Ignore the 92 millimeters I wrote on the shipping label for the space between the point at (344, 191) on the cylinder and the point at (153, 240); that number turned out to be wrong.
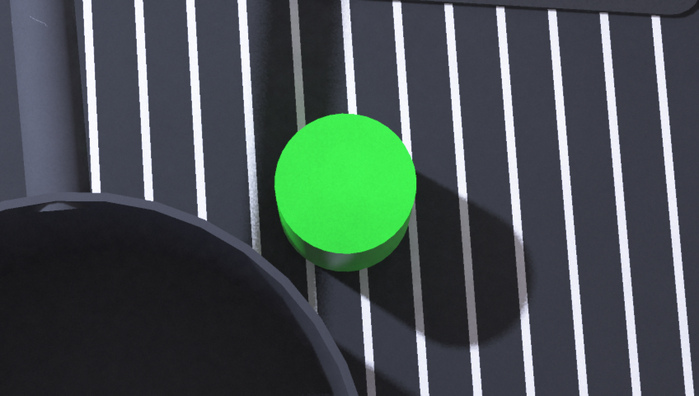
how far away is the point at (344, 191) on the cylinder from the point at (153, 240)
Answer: 75 millimeters
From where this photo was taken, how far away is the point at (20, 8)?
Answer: 706 millimeters
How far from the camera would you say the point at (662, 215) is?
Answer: 823 millimeters
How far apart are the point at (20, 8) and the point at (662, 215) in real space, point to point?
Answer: 272 millimeters
